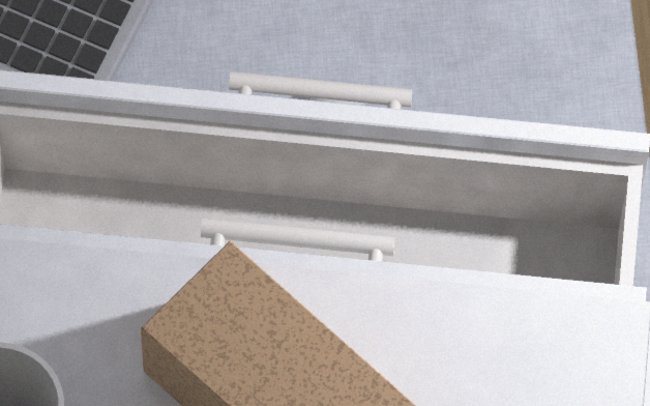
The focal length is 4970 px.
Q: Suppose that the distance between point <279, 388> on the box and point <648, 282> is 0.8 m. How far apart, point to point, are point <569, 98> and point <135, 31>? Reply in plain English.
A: 0.4 m
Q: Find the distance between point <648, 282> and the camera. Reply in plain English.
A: 4 m from the camera.
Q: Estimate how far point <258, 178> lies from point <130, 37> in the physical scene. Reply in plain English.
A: It comes to 0.4 m.
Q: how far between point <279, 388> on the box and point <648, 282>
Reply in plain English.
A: You said it's 0.8 m.
